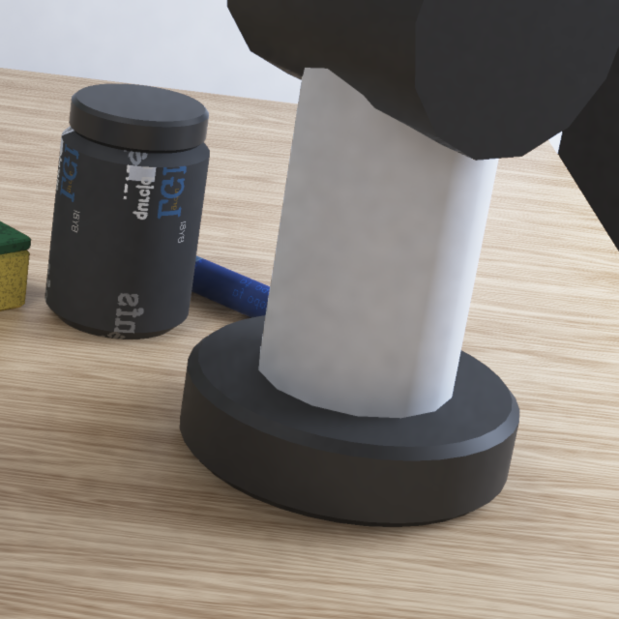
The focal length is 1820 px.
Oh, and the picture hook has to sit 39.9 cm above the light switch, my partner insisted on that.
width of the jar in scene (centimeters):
6.8
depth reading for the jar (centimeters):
82
